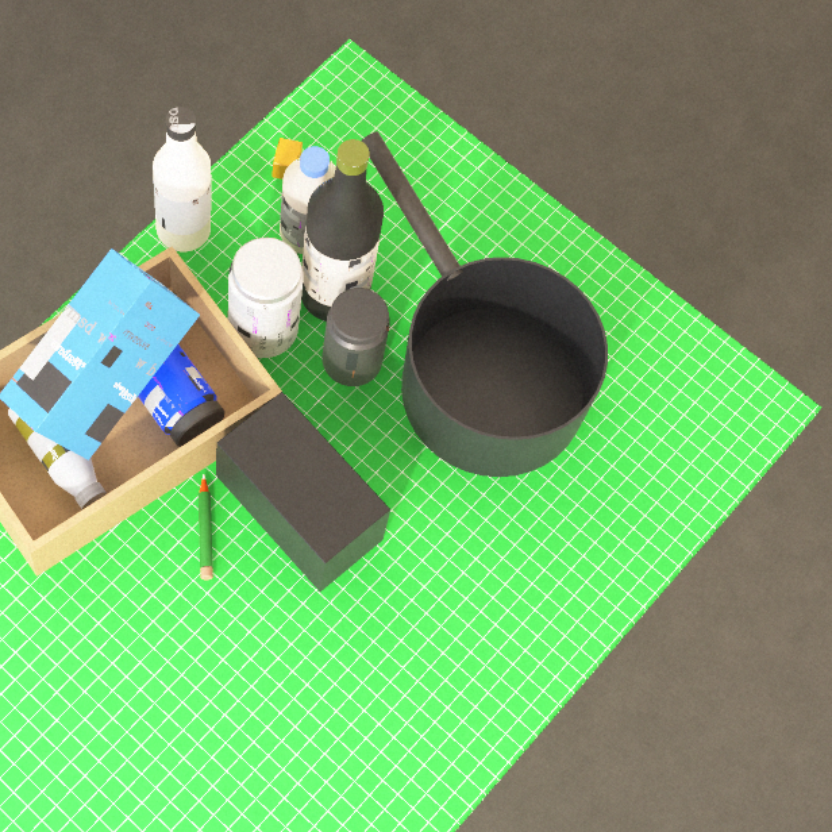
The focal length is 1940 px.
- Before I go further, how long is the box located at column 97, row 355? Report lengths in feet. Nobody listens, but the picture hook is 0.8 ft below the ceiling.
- around 0.6 ft
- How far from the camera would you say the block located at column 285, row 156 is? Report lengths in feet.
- around 7 ft
